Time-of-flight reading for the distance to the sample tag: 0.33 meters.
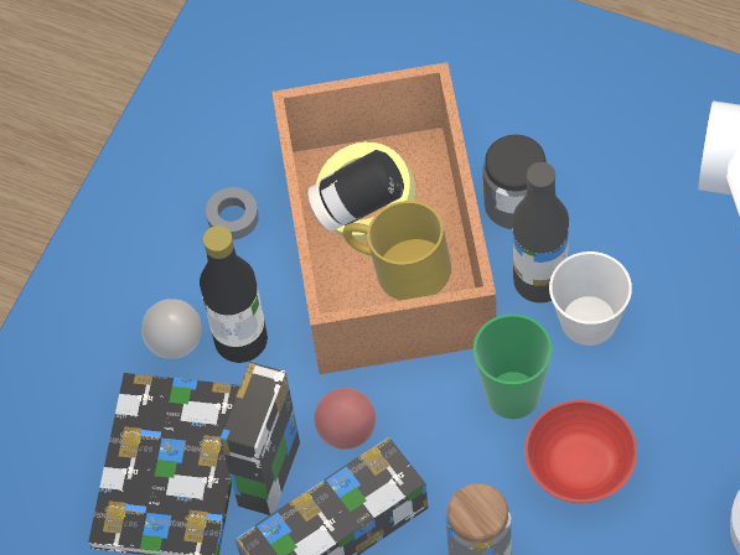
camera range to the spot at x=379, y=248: 2.7 meters
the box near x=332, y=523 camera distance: 2.5 meters
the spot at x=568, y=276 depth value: 2.7 meters
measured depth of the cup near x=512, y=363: 2.7 meters
